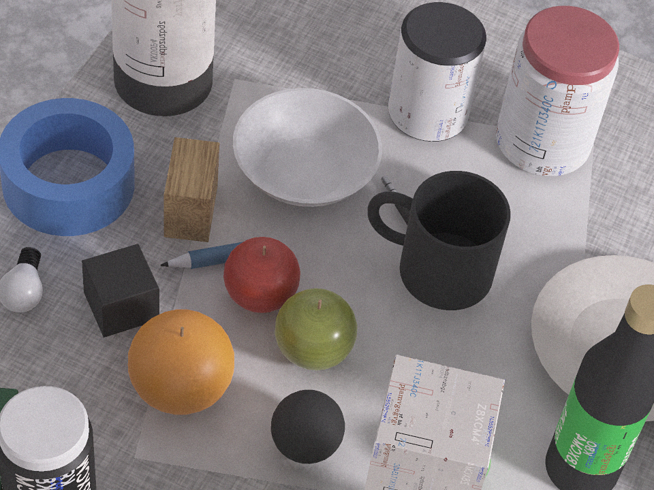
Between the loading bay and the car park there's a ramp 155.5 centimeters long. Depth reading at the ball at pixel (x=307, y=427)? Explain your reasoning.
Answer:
Actual size ≈ 5.5 cm
Edge pixels: (271, 426), (344, 426)
Size in pixels = 344 - 271 = 73 px
Focal length ≈ 1660 px
Distance from the camera = focal length * actual size / size in pixels = 1660 * 5.5 / 73 = 125.1 cm
